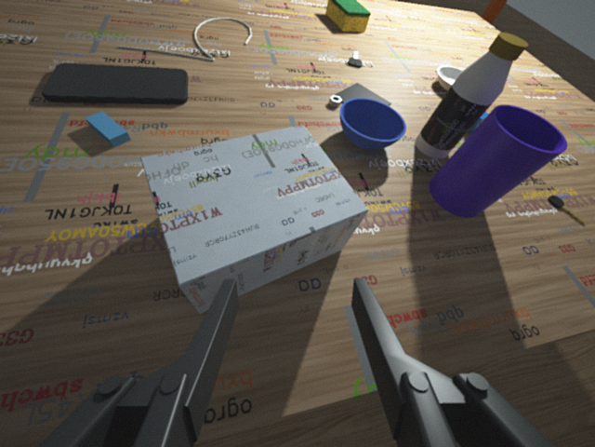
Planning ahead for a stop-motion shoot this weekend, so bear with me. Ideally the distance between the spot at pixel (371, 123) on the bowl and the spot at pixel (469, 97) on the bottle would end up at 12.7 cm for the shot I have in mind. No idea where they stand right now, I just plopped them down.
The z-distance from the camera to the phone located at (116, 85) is 31.2 cm.
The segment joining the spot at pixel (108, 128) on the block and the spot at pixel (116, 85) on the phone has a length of 8.8 cm.
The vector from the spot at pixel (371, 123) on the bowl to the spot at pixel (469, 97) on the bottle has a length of 11.7 cm.
